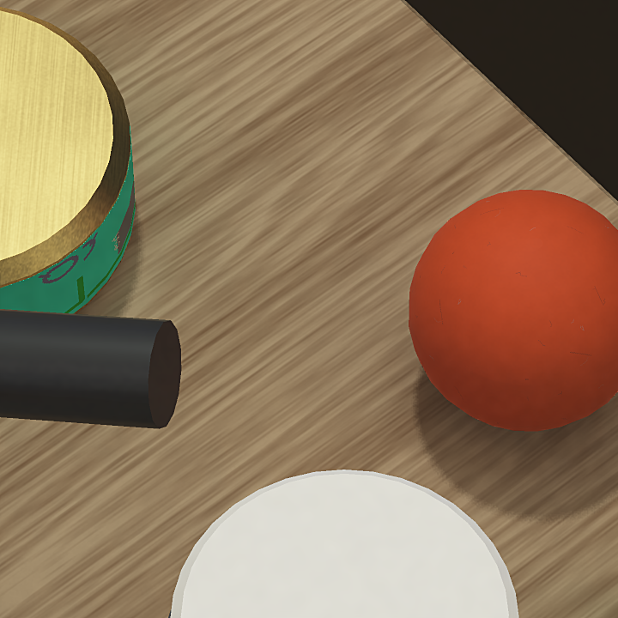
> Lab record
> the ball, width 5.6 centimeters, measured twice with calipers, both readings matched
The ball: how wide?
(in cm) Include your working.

Real span ≈ 5.6 cm, as given
There's nothing to calculate: the width is 5.6 cm.
